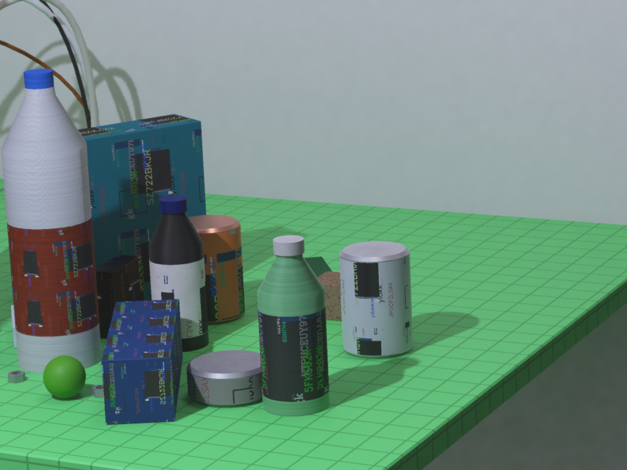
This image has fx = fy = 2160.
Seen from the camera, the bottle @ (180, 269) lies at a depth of 2.29 metres.
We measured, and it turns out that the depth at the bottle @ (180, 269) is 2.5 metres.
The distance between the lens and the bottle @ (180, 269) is 2.5 metres.
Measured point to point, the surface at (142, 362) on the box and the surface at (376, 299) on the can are 0.31 metres apart.
